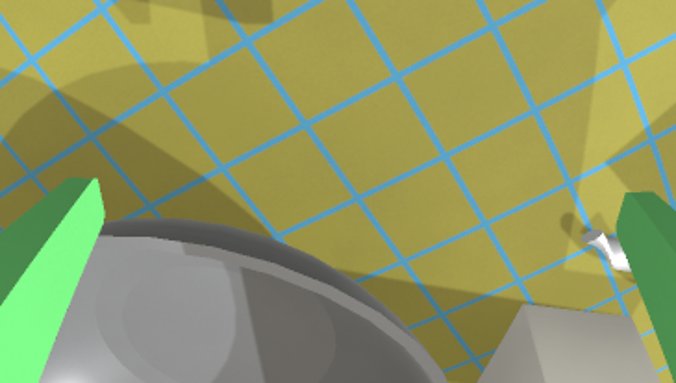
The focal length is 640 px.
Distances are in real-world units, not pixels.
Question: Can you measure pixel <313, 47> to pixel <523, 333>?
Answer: 0.101m.

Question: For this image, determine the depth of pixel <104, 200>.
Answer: 0.163m.

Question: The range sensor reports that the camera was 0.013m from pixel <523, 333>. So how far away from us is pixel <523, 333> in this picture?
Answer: Roughly 0.176m. The 0.013m figure must have the wrong number or unit.

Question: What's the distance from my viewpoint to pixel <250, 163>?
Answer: 0.155m.

